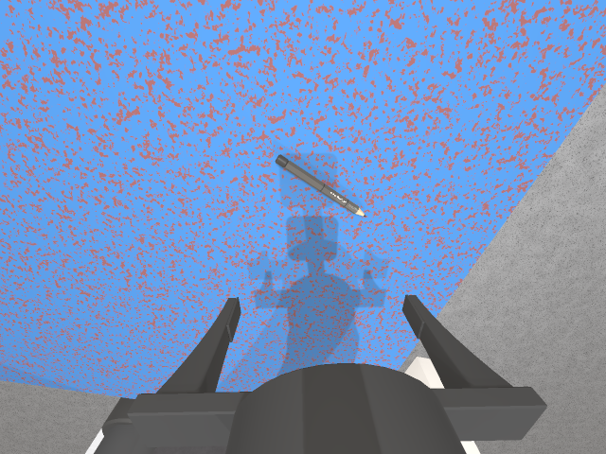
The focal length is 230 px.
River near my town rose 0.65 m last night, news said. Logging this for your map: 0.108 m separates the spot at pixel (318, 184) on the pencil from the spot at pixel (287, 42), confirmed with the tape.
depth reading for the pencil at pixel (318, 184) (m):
0.206
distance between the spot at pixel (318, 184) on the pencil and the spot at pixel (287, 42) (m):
0.108
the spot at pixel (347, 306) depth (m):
0.283
